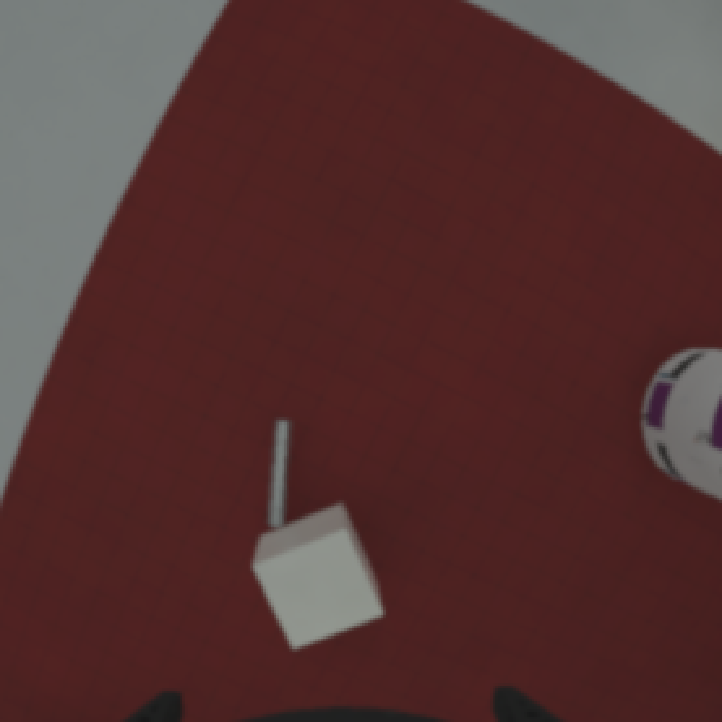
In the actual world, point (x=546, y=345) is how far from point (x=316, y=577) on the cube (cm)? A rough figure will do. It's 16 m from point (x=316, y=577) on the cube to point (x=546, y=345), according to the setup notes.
I think there's been a mix-up: it looks like 16 cm, not 16 m.
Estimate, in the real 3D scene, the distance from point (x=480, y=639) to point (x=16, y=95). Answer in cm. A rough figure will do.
108 cm
